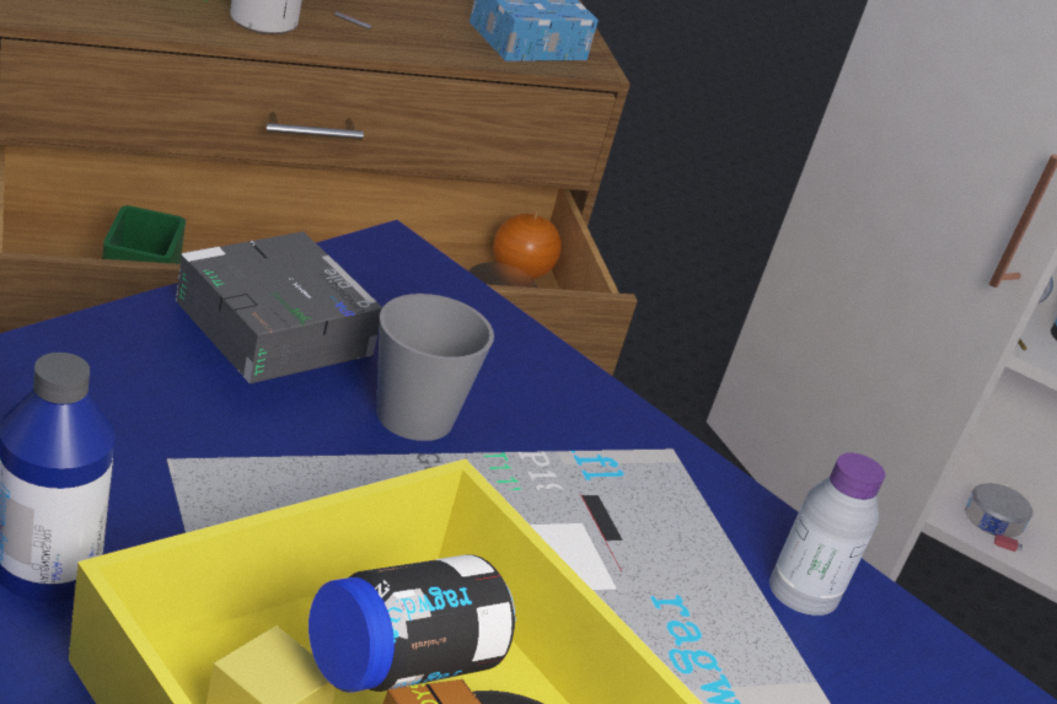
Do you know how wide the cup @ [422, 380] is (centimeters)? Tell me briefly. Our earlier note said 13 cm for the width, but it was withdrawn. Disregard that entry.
6.9 cm wide.
